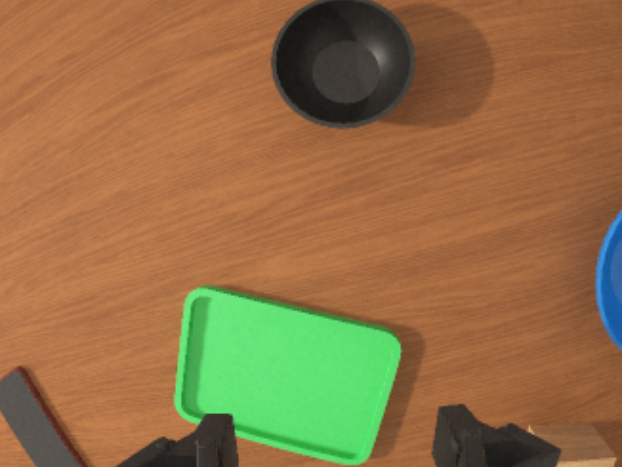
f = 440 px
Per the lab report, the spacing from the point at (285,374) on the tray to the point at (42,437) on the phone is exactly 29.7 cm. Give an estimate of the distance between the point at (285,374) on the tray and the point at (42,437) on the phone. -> 29.7 cm.
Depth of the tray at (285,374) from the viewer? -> About 33.9 cm.
